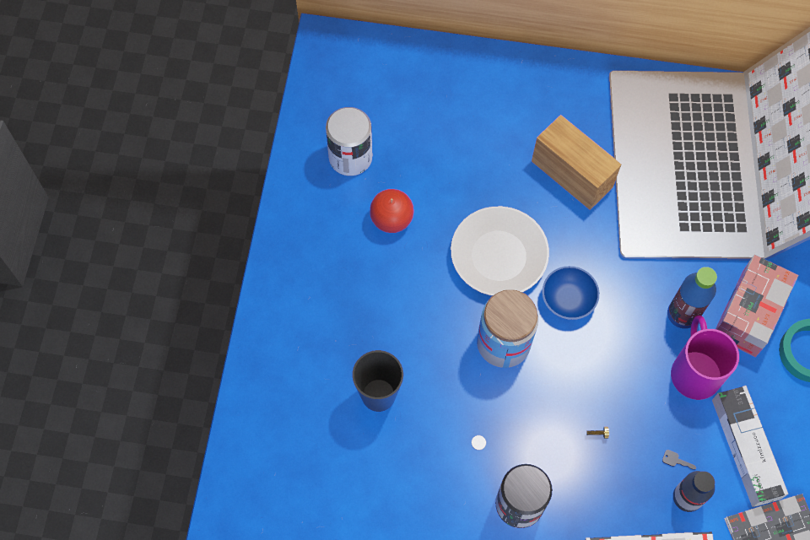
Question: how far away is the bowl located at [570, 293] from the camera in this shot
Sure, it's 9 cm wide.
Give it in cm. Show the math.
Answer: Physical span = 9.0 cm (from the question)
Endpoints: (542, 292), (599, 292)
Span in the image = 599 - 542 = 57 px
Focal length: about 1210 px
Distance from the camera = focal length * physical span / span in the image = 1210 * 9.0 / 57 = 191.1 cm
